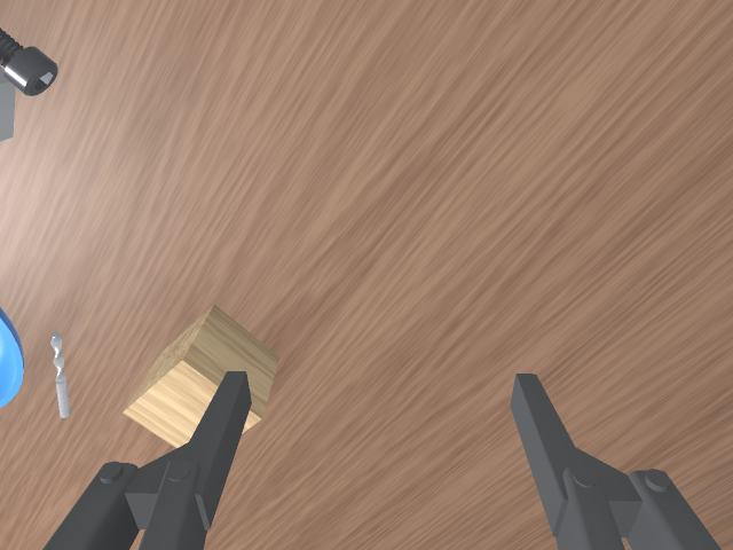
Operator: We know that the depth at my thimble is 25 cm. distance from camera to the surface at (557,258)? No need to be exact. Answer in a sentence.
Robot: Its depth is about 21 cm.
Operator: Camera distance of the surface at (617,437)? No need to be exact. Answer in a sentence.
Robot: It's 26 cm away.
